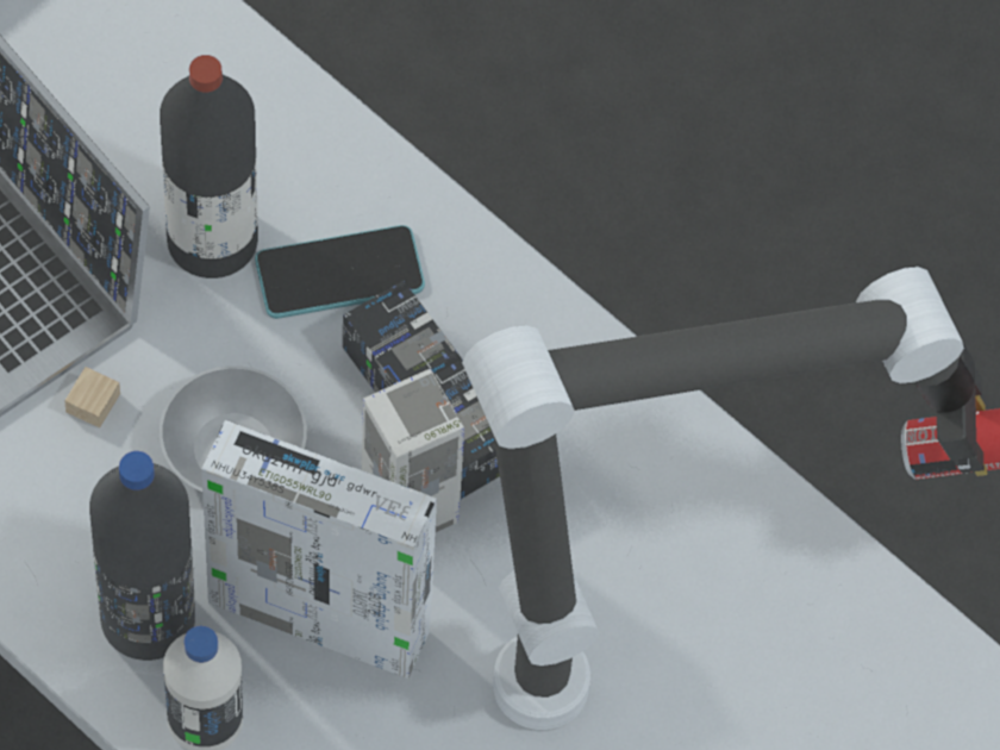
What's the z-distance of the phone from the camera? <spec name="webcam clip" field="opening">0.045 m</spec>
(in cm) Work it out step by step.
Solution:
Physical size ~ 15.3 cm
Edge pixels: (261, 285), (418, 257)
Size in the image = sqrt((418 - 261)**2 + (285 - 257)**2) = 159 px
Focal length ~ 4620 px
Distance = focal length * physical size / size in the image = 4620 * 15.3 / 159 = 444.6 cm
